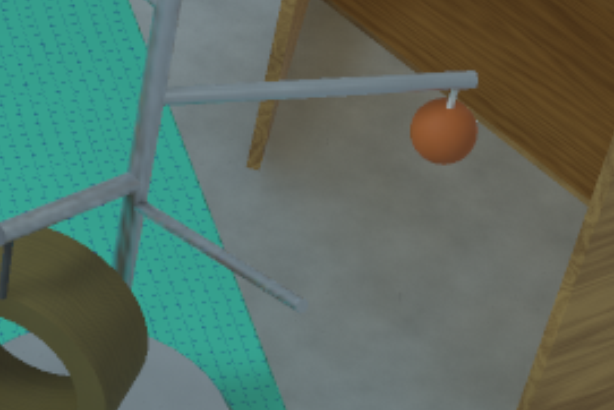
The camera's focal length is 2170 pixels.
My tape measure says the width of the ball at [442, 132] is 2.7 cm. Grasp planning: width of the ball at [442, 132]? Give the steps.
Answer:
Physical span = 2.7 cm (from the question)
Answer: 2.7 cm
